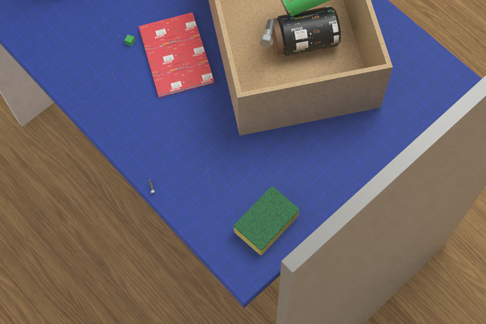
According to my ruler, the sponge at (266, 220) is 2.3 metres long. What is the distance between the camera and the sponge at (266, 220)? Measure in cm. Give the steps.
2.3 metres can't be right, so I'll go by the picture.
Real size ≈ 11.7 cm
Edges: (245, 242), (286, 198)
Size in the image = √((286 - 245)² + (242 - 198)²) = 60 px
Focal length ≈ 830 px
Distance = focal length × real size / size in the image = 830 × 11.7 / 60 = 161.8 cm
